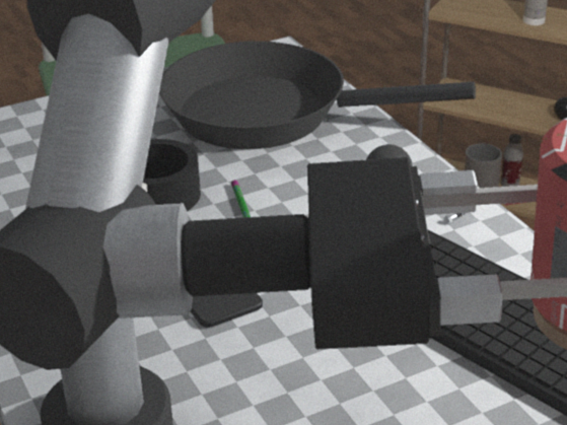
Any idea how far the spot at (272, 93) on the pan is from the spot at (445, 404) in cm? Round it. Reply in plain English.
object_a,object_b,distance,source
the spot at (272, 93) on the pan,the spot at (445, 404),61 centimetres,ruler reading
Straight-line distance, the spot at (272, 93) on the pan to the spot at (445, 404): 61 centimetres.
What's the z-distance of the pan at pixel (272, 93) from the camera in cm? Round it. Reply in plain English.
In camera coordinates, the pan at pixel (272, 93) has a depth of 149 centimetres.
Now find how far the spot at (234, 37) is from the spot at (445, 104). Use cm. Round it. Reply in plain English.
The direct distance between the spot at (445, 104) and the spot at (234, 37) works out to 114 centimetres.
